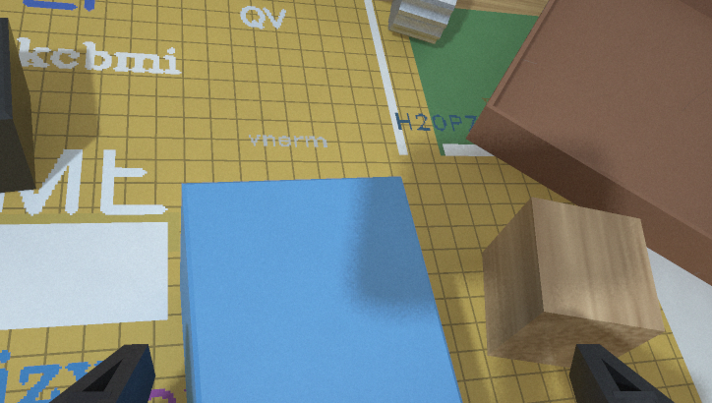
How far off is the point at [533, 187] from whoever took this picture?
Roughly 23.9 cm
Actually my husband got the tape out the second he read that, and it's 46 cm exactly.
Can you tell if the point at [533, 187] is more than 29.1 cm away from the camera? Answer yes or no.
Yes
